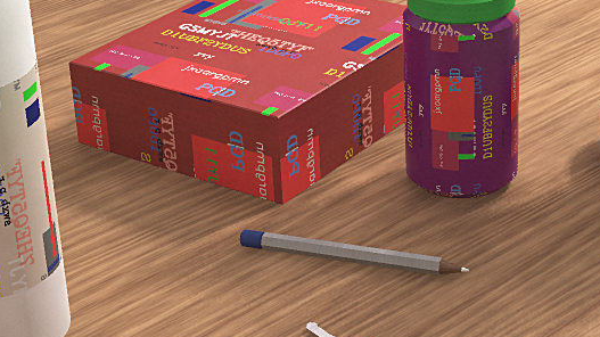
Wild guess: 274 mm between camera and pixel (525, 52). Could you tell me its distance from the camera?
approximately 1116 mm

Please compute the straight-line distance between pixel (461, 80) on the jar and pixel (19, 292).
approximately 280 mm

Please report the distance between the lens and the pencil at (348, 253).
approximately 857 mm

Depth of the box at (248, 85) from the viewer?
approximately 942 mm

